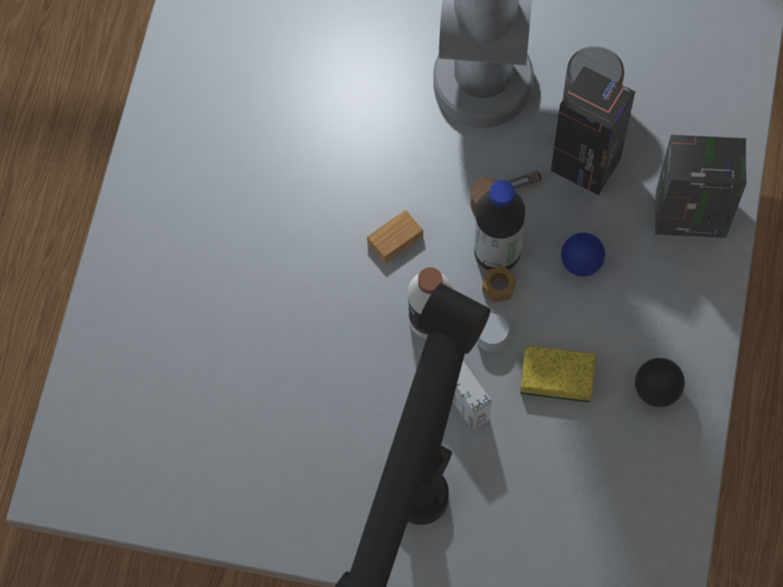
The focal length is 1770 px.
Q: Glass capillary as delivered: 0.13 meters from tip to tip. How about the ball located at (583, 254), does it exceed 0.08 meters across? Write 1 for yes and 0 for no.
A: 0
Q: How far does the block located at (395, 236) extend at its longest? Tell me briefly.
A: 0.07 meters.
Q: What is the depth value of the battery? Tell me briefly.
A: 2.32 meters, roughly.
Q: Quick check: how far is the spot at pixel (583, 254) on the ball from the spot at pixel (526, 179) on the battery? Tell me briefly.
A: Around 0.15 meters, point to point.
